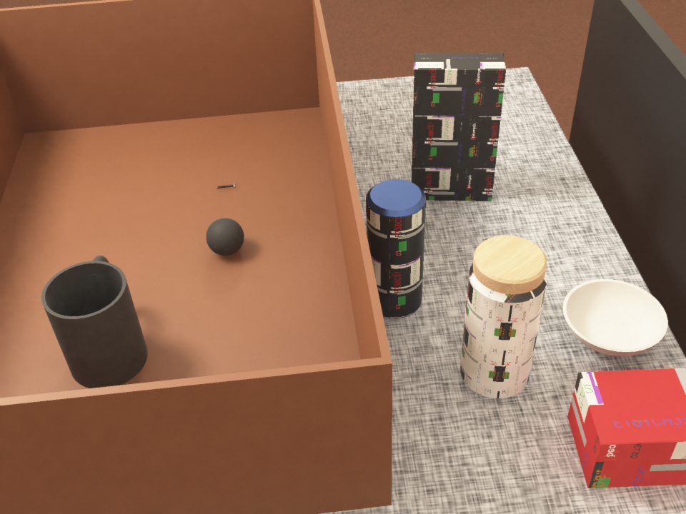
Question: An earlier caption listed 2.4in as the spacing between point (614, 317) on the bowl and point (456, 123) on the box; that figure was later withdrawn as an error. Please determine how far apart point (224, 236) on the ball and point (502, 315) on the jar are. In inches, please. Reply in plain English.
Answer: Measured point to point, point (224, 236) on the ball and point (502, 315) on the jar are 12.7in apart.

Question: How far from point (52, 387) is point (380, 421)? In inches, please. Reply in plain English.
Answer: The Euclidean distance from point (380, 421) to point (52, 387) measures 13.2in.

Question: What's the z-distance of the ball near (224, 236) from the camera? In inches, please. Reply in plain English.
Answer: Seen from the camera, the ball near (224, 236) lies at a depth of 32.2in.

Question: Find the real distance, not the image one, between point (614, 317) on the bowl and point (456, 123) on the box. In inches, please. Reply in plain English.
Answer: From point (614, 317) on the bowl to point (456, 123) on the box it is 10in.

